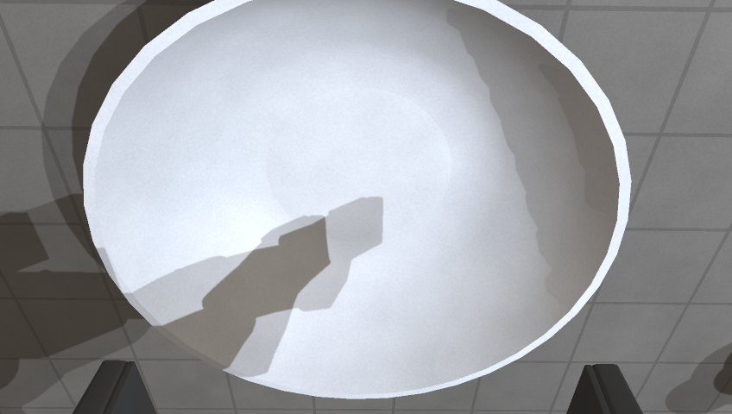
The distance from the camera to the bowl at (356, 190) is 0.19 m.
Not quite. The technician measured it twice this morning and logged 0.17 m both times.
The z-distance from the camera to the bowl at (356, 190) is 0.17 m.
